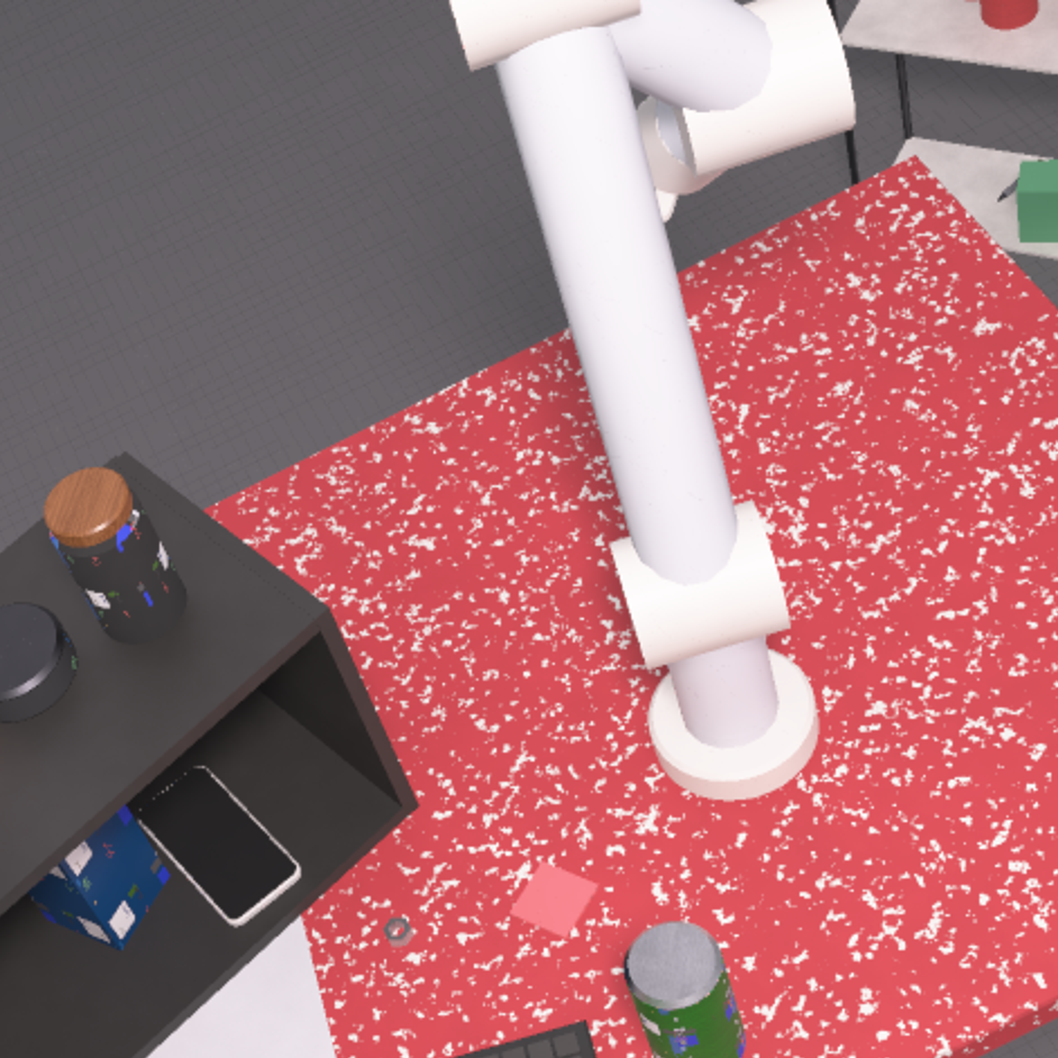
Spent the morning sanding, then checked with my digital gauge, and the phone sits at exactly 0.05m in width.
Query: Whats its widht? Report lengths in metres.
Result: 0.05m
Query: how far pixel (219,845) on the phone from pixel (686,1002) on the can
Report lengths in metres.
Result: 0.32m
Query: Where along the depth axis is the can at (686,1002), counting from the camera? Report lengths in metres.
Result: 1.15m
